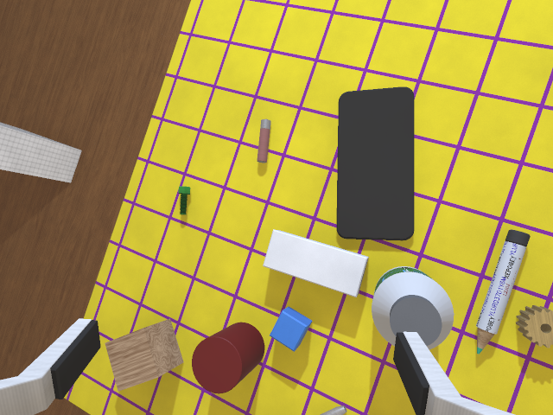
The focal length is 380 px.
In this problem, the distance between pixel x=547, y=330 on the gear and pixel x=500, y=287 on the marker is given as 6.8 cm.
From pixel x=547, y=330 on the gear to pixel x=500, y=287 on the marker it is 6.8 cm.
